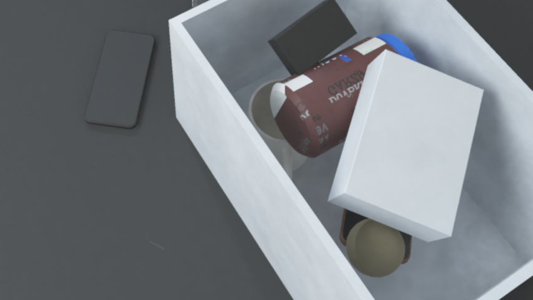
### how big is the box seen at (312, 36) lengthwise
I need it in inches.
3.2 inches.

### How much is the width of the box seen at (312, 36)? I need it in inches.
1.9 inches.

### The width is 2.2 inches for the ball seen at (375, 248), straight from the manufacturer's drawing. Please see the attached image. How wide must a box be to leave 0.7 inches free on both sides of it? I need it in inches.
3.6 inches.

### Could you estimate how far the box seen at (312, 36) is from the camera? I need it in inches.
29.4 inches.

